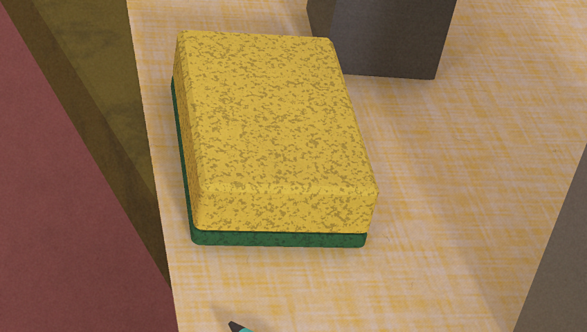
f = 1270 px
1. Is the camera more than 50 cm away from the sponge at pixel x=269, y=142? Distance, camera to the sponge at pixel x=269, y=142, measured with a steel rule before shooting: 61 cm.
yes
